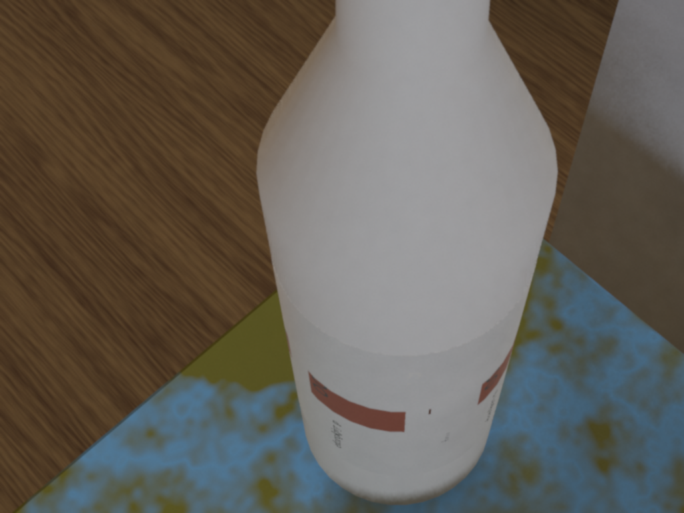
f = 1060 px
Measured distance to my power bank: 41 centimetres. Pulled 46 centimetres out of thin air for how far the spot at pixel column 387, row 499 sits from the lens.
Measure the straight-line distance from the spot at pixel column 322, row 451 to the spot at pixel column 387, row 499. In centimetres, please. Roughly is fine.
The direct distance between the spot at pixel column 322, row 451 and the spot at pixel column 387, row 499 works out to 3 centimetres.
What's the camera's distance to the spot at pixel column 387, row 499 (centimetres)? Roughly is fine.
Measured from the camera, the spot at pixel column 387, row 499 is 41 centimetres away.
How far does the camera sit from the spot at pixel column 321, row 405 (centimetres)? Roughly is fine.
The spot at pixel column 321, row 405 has a depth from the camera of 35 centimetres.
